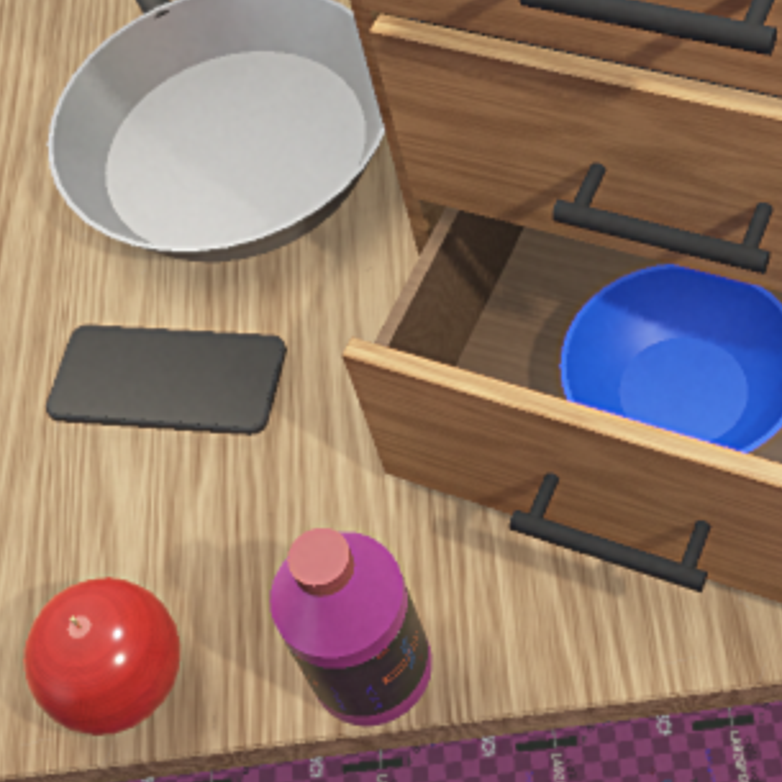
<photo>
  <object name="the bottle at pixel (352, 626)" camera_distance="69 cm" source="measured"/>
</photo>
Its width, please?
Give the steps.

Distance ~ 69.0 cm, as given
Edges: (293, 654), (408, 597)
Apparent size = sqrt((408 - 293)**2 + (654 - 597)**2) = 128 px
Focal length ~ 1560 px
Physical size = distance * apparent size / focal length = 69.0 * 128 / 1560 = 5.7 cm
